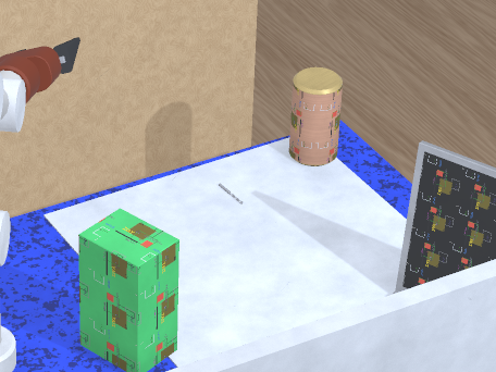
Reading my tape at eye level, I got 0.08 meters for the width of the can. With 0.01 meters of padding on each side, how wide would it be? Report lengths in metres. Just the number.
0.1

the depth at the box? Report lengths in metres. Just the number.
2.86

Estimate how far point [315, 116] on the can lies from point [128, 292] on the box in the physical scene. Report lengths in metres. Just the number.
0.62

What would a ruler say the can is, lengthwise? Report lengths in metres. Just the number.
0.17

